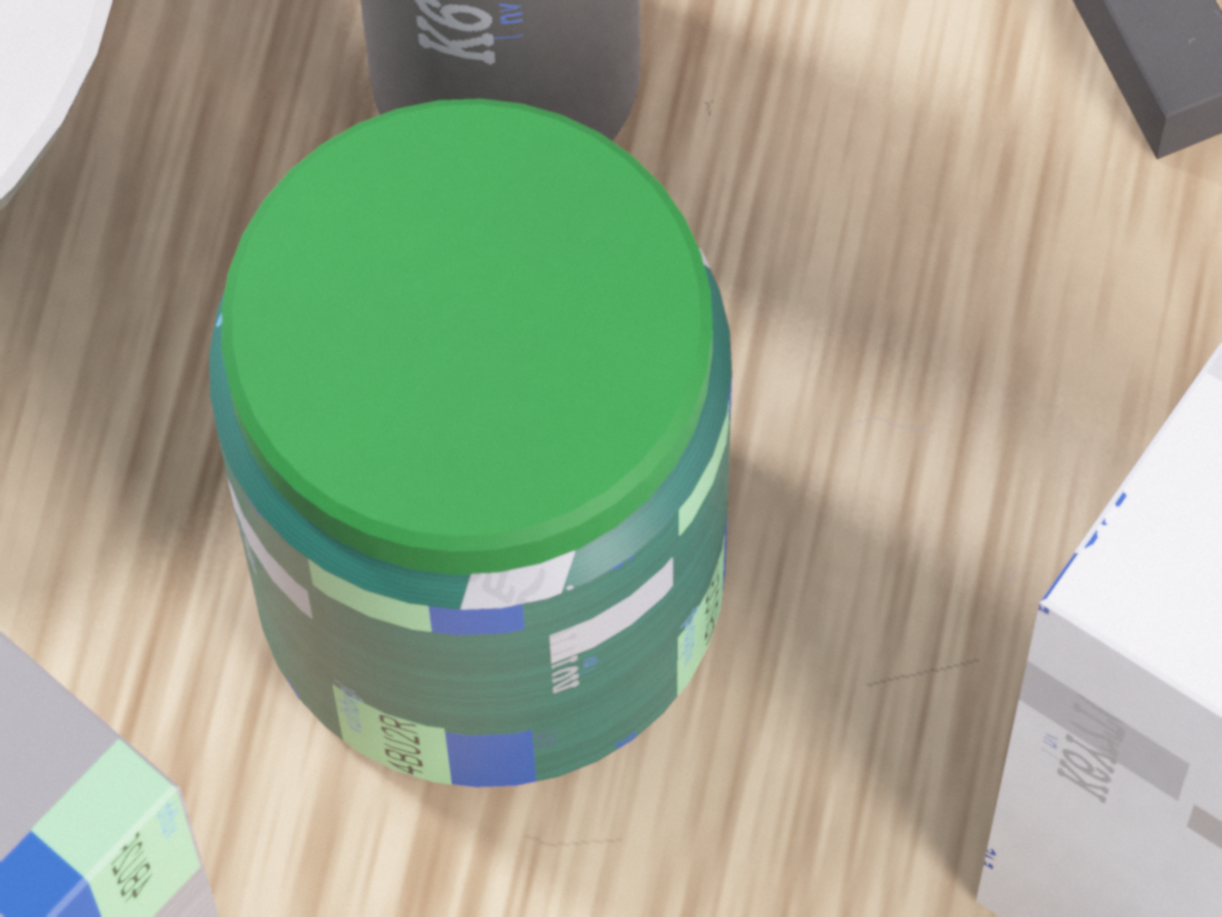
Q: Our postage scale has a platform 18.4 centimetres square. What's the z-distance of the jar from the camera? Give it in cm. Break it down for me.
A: Real size ≈ 8.6 cm
Edges: (220, 443), (729, 443)
Size in the image = 729 − 220 = 509 px
Focal length ≈ 4850 px
Distance = focal length × real size / size in the image = 4850 × 8.6 / 509 = 81.9 cm
